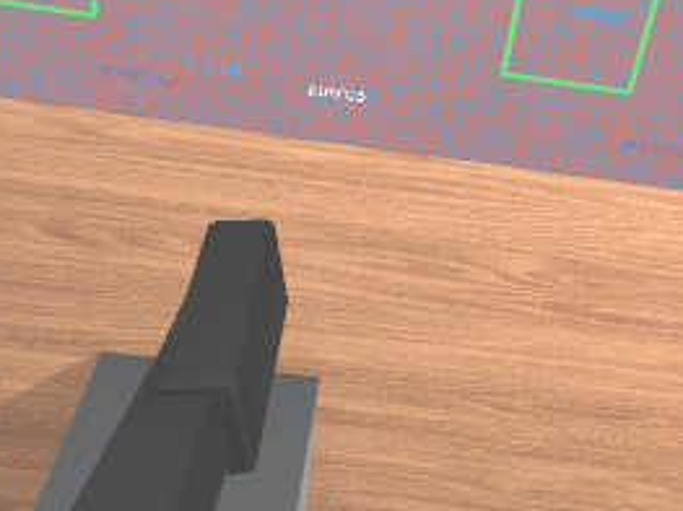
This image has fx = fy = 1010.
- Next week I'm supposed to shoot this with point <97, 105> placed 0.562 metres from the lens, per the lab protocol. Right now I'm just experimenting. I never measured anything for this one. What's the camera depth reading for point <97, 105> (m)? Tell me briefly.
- The range from the camera to point <97, 105> is 0.483 metres.
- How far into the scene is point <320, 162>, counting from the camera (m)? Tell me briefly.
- The distance between the lens and point <320, 162> is 1.472 metres.
